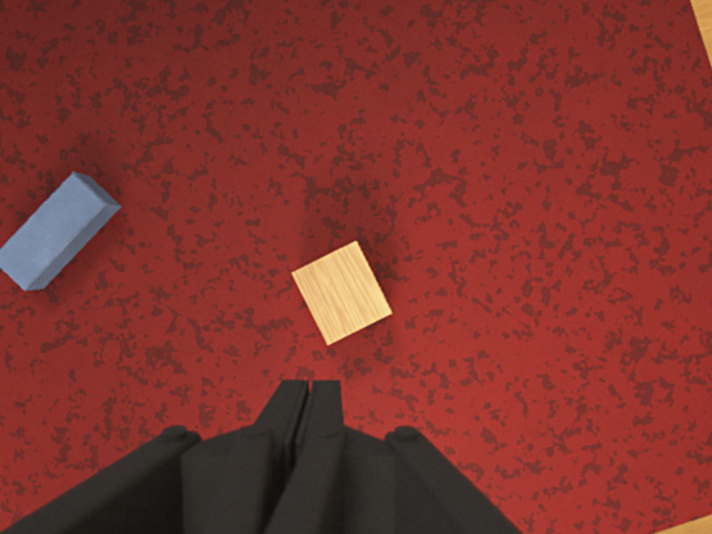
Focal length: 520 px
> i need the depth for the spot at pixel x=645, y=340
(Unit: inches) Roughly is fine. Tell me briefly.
Depth: 15 inches.
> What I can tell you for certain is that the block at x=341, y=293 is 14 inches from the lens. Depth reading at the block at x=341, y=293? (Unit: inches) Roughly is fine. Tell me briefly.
14 inches, going by the figure you gave.
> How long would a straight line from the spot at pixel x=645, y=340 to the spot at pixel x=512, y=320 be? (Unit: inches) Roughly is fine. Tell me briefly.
4 inches
